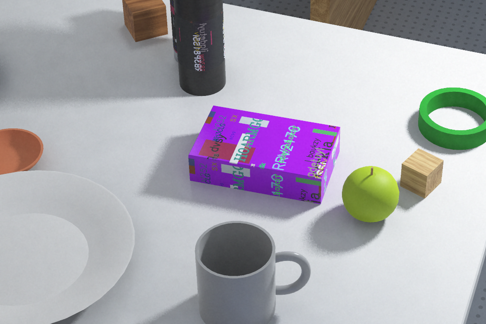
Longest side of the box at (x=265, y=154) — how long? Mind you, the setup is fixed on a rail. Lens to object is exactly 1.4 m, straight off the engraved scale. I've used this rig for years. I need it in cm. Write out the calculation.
Depth = 140.0 cm (as stated)
Edges: (195, 141), (334, 166)
Apparent size = √((334 − 195)² + (166 − 141)²) = 141 px
Focal length ≈ 1210 px
Physical size = depth × apparent size / focal length = 140.0 × 141 / 1210 = 16.3 cm
